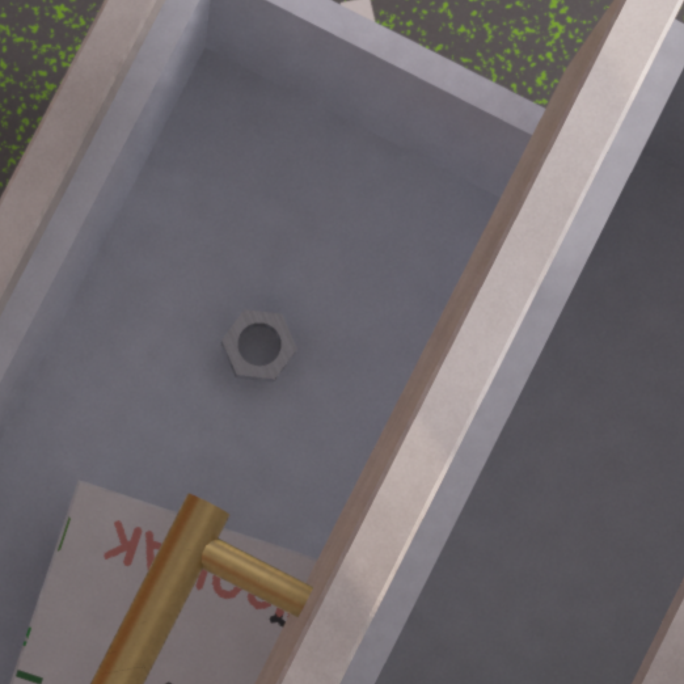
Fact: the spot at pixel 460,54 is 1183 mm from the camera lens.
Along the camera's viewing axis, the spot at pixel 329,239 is 1006 mm out.
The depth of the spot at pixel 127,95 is 901 mm.
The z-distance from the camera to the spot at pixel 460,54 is 1183 mm.
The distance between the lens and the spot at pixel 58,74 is 1174 mm.
